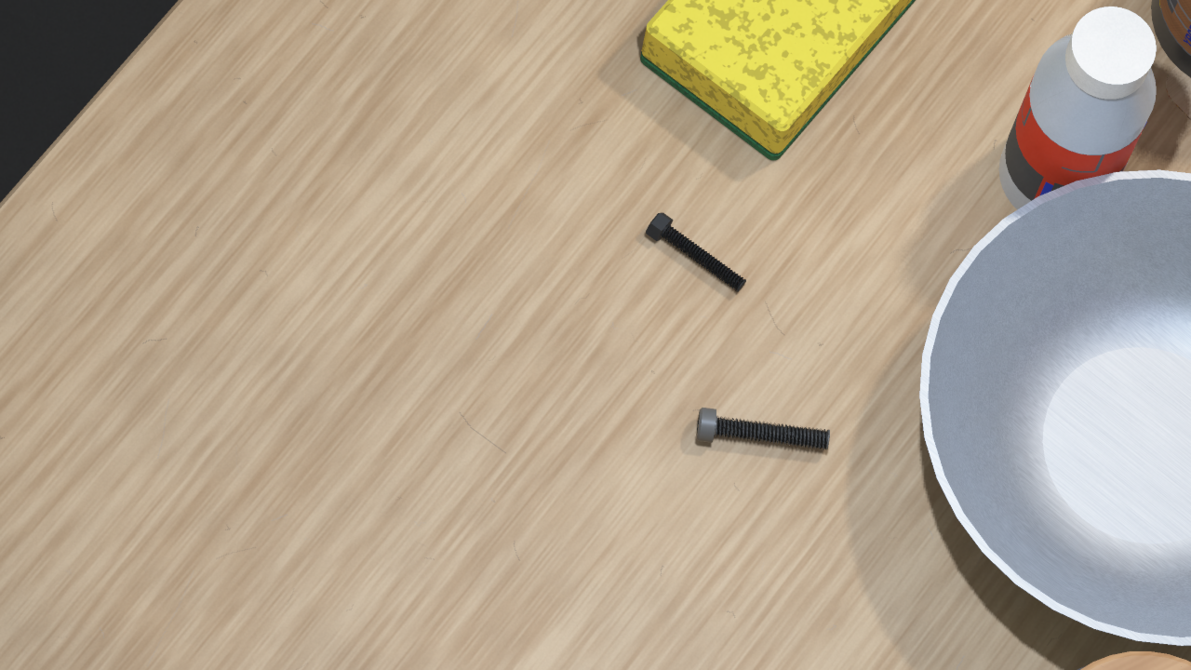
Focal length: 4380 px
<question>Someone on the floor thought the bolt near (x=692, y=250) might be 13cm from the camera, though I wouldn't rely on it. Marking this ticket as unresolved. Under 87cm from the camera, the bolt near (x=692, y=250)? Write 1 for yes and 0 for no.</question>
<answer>0</answer>
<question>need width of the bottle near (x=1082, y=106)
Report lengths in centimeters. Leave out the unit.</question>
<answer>4</answer>
